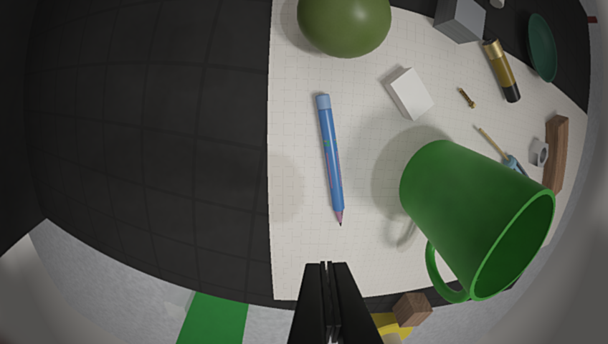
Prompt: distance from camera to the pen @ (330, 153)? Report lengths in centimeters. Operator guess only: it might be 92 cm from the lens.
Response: 15.5

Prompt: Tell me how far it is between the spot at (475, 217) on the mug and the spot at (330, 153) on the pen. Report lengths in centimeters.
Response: 10.4

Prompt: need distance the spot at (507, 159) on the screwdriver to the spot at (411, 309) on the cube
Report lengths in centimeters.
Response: 20.7

